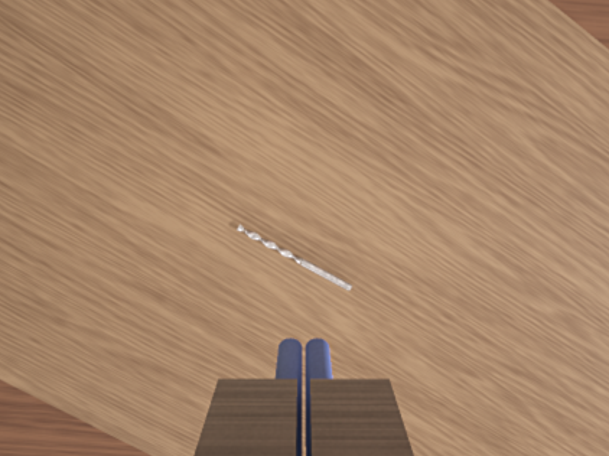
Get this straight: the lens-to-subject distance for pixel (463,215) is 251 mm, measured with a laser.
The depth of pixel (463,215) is 251 mm.
